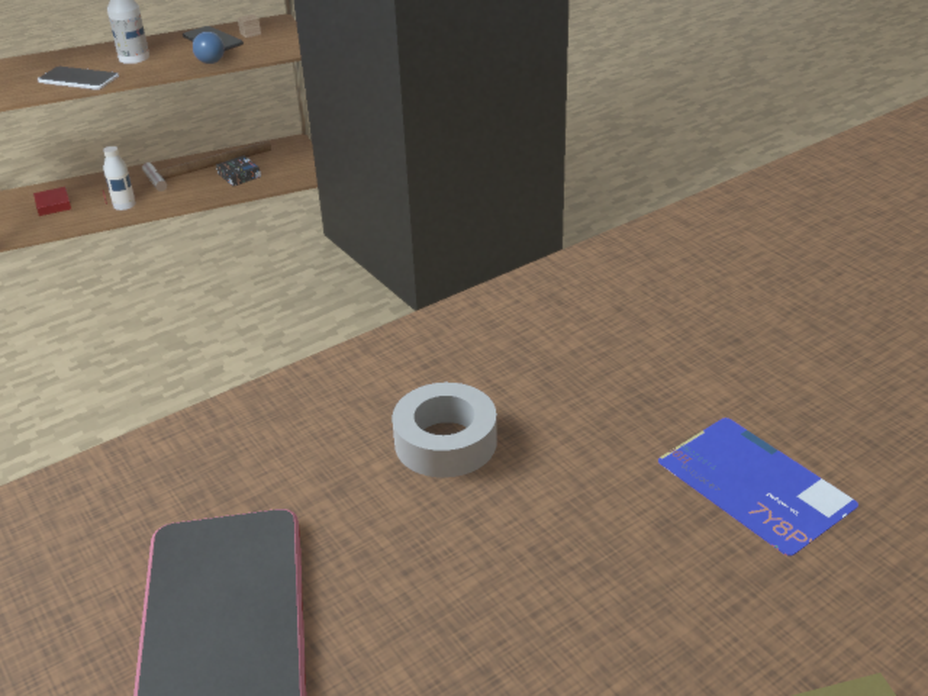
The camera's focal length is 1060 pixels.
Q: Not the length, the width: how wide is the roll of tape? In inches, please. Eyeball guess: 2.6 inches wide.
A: 2.1
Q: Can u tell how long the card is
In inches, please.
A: 3.3
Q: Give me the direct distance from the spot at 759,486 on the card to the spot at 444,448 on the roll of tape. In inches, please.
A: 6.3
